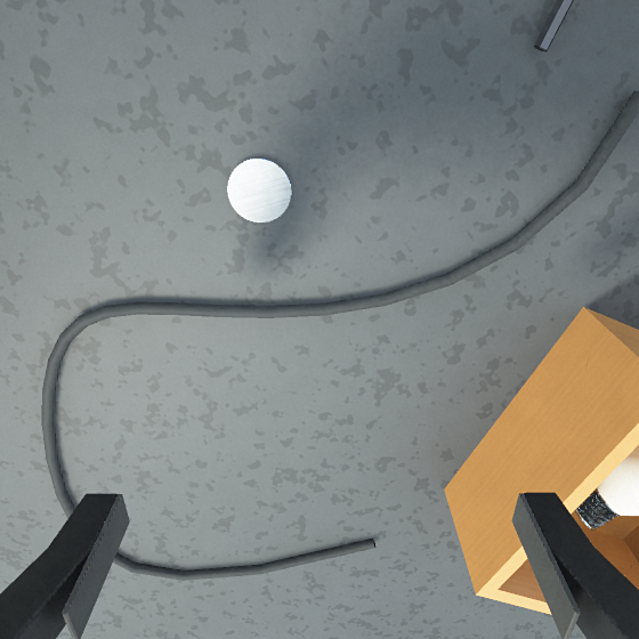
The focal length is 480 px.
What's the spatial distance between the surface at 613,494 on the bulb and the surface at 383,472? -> I get 10 centimetres.
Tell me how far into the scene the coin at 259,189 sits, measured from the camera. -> 16 centimetres from the camera.
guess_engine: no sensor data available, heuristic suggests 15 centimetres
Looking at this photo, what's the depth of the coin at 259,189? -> I'd say 16 centimetres.
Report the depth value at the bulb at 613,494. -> About 21 centimetres from the camera.
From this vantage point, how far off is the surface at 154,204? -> Its depth is about 17 centimetres.
